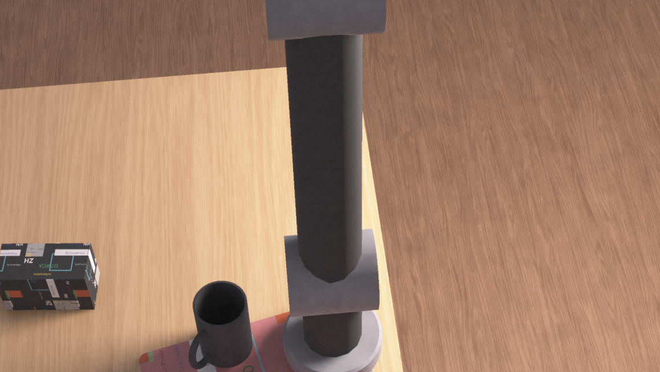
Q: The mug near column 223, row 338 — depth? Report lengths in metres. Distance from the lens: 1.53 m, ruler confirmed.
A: 1.53 m
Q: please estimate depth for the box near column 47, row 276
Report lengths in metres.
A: 1.6 m
